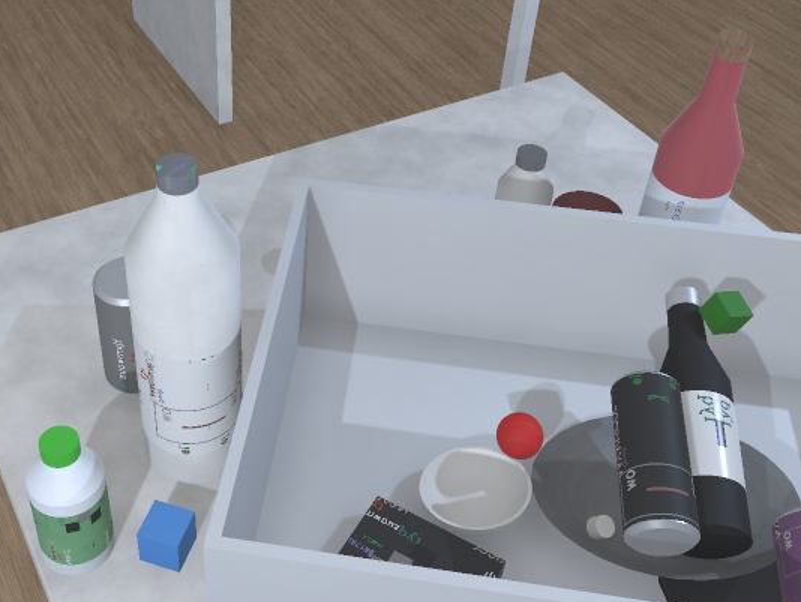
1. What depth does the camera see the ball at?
About 89.8 cm from the camera.
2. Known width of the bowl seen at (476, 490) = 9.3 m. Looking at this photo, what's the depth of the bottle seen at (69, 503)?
Close to 80.4 cm.
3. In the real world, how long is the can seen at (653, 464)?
About 13.8 cm, I think.
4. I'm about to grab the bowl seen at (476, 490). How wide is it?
That 9.3 m doesn't fit this picture. I'd estimate 9.3 cm.
